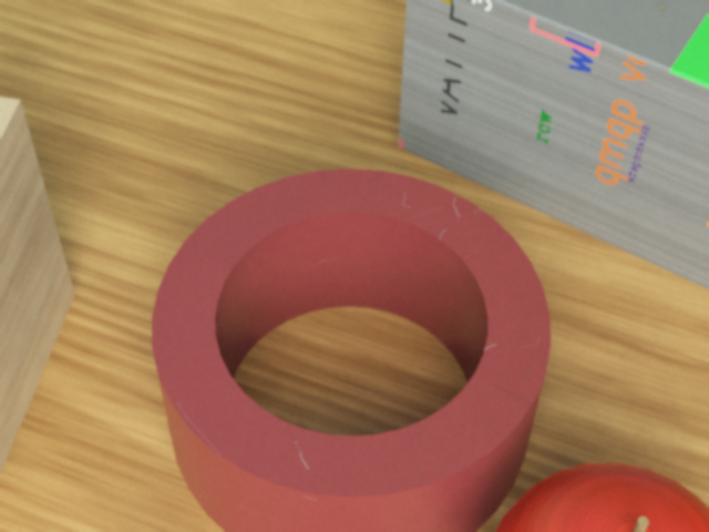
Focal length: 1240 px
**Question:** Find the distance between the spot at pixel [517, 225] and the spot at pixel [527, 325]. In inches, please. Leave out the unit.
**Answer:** 3.5

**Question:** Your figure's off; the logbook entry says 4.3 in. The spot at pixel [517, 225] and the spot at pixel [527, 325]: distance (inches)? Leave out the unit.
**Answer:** 4.3

